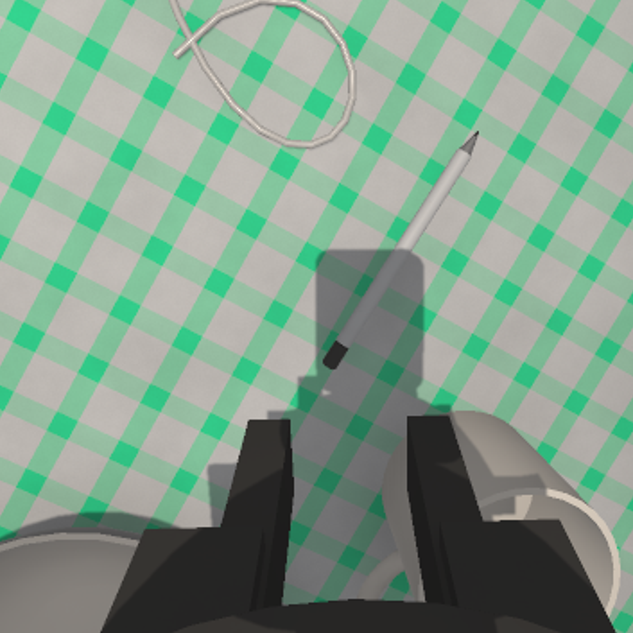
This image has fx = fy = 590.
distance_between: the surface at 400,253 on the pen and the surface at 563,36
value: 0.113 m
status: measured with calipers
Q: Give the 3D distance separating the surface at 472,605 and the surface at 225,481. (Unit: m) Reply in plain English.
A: In the real scene, the surface at 472,605 and the surface at 225,481 are separated by 0.205 m, point to point.
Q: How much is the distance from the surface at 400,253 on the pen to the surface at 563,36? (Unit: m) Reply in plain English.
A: As the crow flies, the surface at 400,253 on the pen to the surface at 563,36 is 0.113 m.
